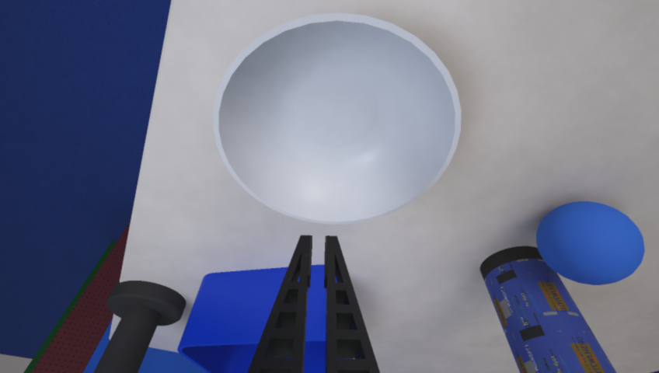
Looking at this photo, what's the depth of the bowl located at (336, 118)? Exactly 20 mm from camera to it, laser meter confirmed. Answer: Roughly 20 centimetres. The 20 mm figure must have the wrong number or unit.
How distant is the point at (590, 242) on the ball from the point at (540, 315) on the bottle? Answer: around 8 centimetres
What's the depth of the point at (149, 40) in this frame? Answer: around 95 centimetres
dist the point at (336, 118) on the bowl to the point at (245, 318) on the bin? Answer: around 23 centimetres
